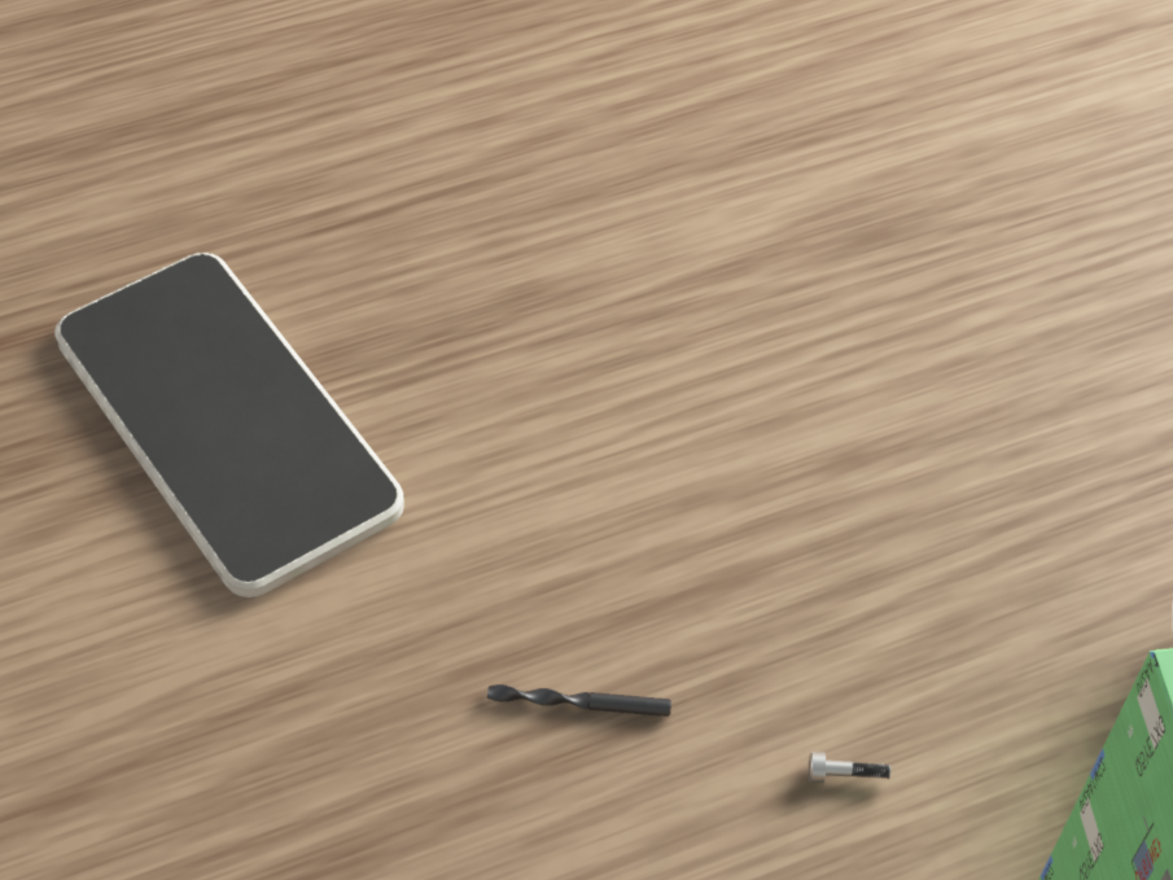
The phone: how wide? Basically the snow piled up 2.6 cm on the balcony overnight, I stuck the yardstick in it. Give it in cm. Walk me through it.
Distance ≈ 73.6 cm
Opposite edges: (149, 475), (305, 365)
Size in pixels = sqrt((305 - 149)^2 + (475 - 365)^2) = 191 px
Focal length ≈ 2090 px
Real size = distance * size in pixels / focal length = 73.6 * 191 / 2090 = 6.7 cm
